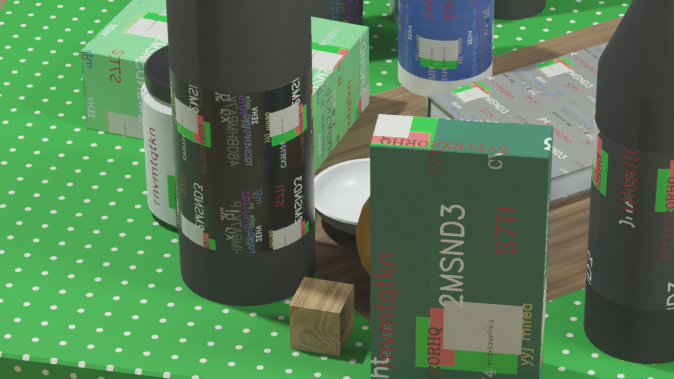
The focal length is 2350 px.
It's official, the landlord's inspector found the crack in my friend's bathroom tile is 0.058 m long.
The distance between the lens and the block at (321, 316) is 1.43 m.
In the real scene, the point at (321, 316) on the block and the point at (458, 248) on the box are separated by 0.12 m, point to point.
